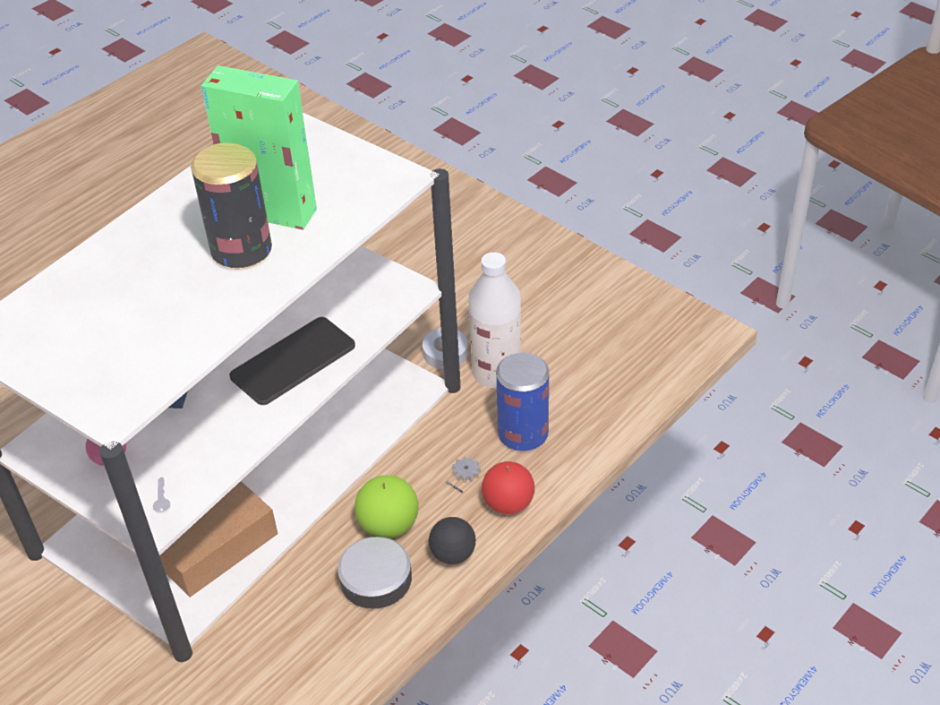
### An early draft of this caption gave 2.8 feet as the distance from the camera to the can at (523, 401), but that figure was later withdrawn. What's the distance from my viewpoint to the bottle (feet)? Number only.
5.7

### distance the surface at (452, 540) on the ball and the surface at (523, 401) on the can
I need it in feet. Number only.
0.7

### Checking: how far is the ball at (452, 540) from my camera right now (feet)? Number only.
5.2

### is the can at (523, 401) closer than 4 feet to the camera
No

